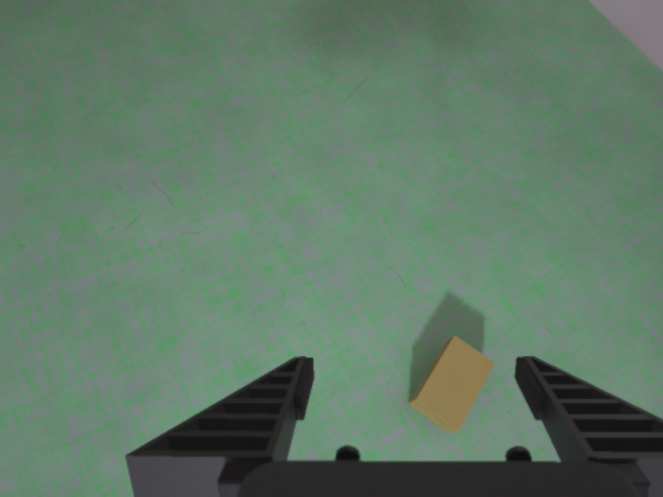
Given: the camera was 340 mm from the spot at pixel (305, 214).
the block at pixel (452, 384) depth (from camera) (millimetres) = 268
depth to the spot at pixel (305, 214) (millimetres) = 340
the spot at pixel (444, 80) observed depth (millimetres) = 410
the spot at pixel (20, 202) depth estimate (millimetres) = 331
